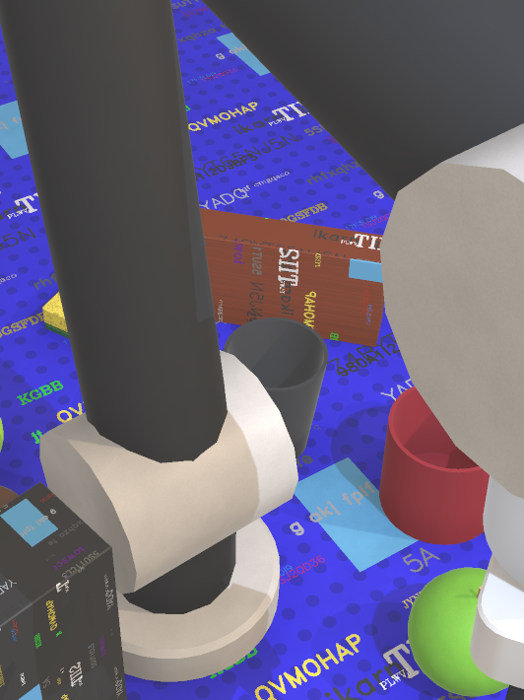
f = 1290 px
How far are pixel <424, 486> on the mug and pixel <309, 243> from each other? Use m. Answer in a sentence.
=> The distance from pixel <424, 486> on the mug to pixel <309, 243> is 0.236 m.
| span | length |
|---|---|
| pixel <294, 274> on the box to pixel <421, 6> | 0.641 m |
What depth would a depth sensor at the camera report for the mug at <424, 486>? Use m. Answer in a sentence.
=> The mug at <424, 486> has a depth from the camera of 0.885 m.
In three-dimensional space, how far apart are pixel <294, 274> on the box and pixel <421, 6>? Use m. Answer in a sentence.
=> Measured point to point, pixel <294, 274> on the box and pixel <421, 6> are 0.641 m apart.
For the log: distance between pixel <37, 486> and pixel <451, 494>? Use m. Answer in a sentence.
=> In the real scene, pixel <37, 486> and pixel <451, 494> are separated by 0.313 m, point to point.
